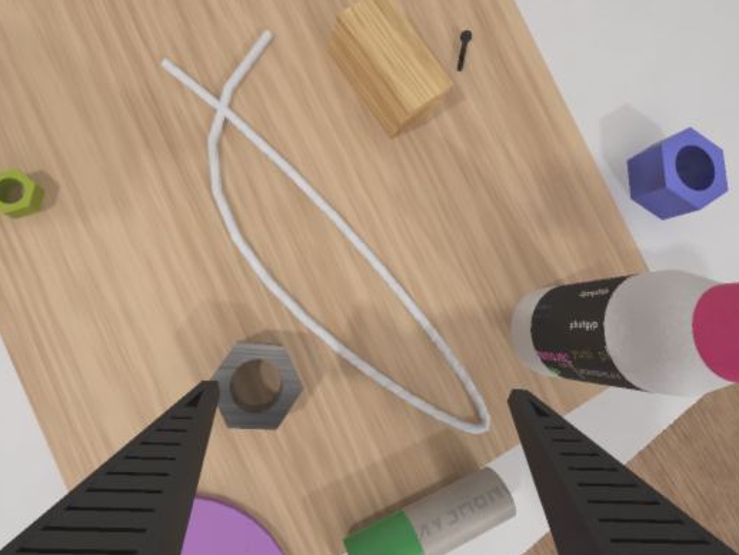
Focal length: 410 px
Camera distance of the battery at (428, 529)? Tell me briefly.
The battery at (428, 529) is at a depth of 163 mm.
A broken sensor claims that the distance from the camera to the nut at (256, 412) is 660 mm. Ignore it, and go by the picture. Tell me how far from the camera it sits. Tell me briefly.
The nut at (256, 412) sits 155 mm from the camera.
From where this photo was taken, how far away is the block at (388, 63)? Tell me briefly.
The camera sees the block at (388, 63) at a depth of 179 mm.
